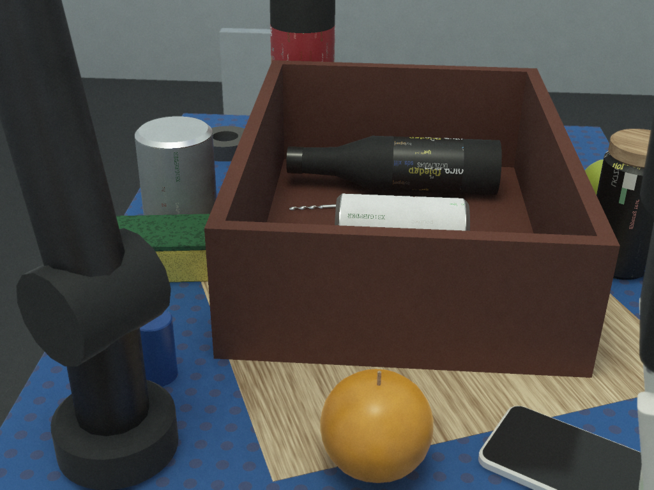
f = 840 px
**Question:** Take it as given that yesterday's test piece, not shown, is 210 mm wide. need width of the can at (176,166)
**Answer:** 71 mm

